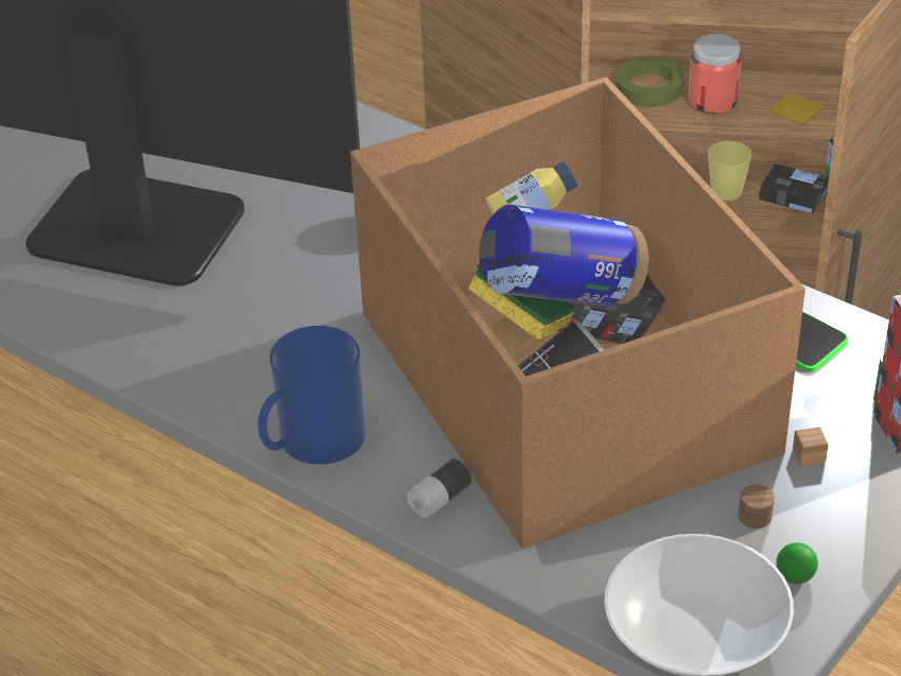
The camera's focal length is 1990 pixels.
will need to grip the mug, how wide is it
10 cm
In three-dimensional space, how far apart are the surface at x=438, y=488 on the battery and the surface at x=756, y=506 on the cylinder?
31 cm
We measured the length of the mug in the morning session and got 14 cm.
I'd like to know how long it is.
14 cm
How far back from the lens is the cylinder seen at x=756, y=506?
195 cm
